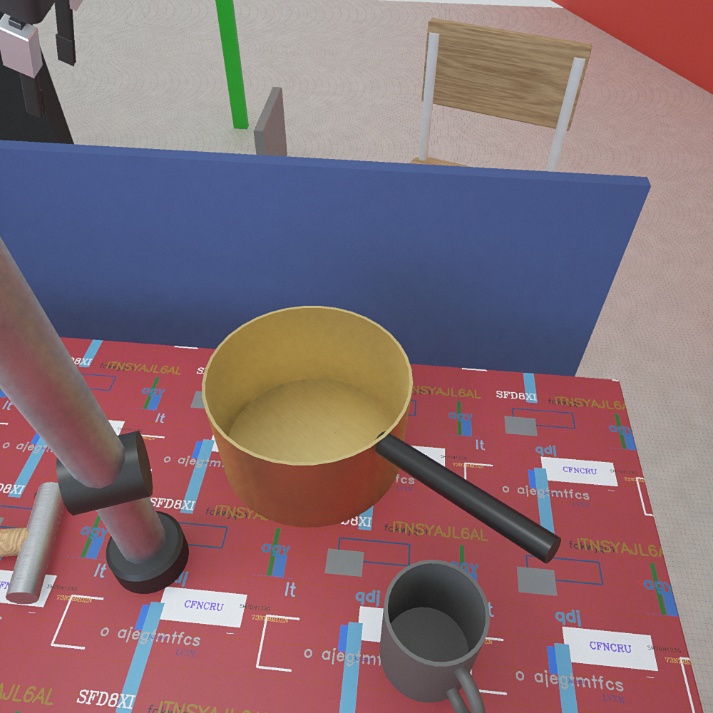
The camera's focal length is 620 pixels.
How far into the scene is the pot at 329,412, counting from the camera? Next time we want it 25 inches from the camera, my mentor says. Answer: The camera depth at the pot at 329,412 is 27.7 inches.
